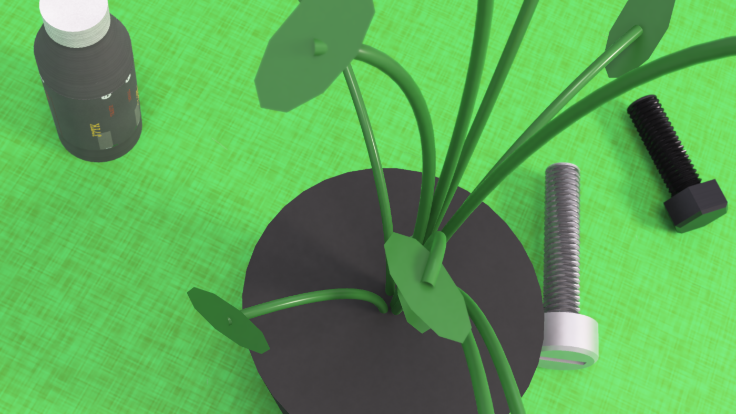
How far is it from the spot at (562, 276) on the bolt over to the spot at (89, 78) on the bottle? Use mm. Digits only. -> 260
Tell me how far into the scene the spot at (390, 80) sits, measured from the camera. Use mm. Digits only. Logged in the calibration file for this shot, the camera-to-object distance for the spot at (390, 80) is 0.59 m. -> 590
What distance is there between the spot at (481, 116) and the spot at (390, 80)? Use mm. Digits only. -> 298
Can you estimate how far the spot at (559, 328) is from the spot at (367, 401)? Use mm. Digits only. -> 146
